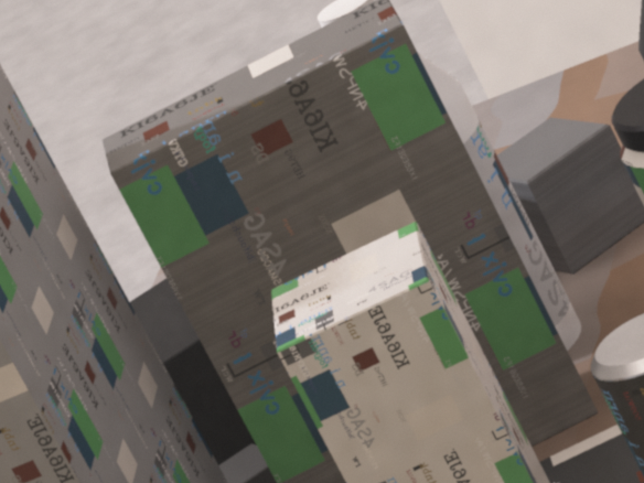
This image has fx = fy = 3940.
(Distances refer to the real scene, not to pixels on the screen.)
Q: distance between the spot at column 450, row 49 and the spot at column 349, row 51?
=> 3.1 metres
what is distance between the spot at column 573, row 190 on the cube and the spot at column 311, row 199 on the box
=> 0.26 metres
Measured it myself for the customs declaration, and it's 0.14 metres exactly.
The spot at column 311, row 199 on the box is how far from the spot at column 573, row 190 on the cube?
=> 0.14 metres
